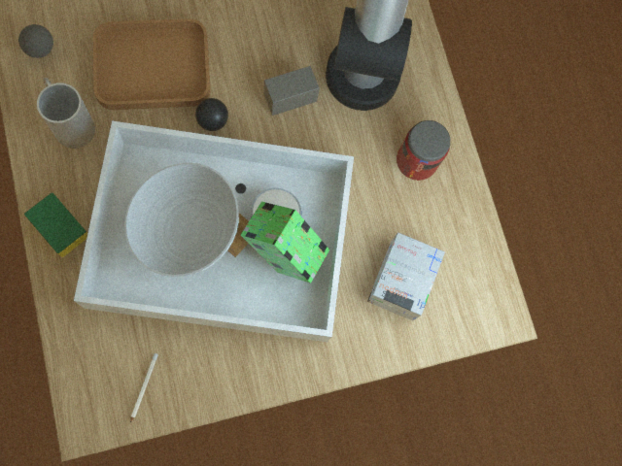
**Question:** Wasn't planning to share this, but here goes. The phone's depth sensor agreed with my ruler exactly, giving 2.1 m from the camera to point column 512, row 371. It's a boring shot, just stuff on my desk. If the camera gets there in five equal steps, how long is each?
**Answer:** 0.42 m

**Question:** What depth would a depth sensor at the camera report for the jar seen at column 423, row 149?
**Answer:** 1.24 m

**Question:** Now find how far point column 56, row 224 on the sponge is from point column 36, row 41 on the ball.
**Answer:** 0.32 m

